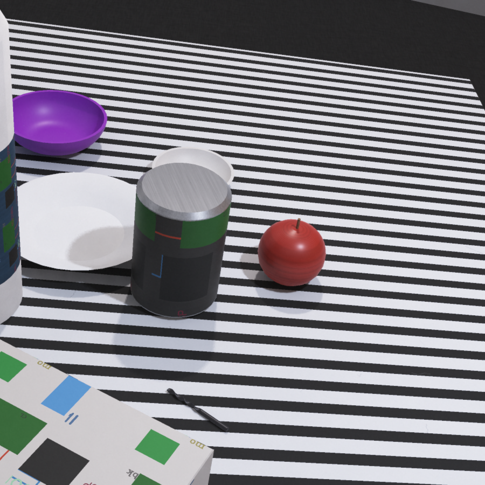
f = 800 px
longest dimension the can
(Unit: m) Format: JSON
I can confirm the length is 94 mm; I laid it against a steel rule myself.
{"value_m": 0.094}
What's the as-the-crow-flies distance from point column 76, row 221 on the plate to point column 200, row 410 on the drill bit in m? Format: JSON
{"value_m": 0.179}
